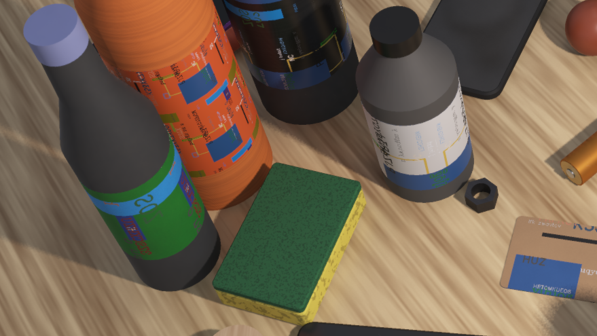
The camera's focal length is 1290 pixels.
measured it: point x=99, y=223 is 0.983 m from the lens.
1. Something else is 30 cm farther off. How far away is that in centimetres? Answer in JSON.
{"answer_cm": 128.3}
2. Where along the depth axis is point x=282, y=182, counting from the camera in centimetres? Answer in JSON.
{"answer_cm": 93.3}
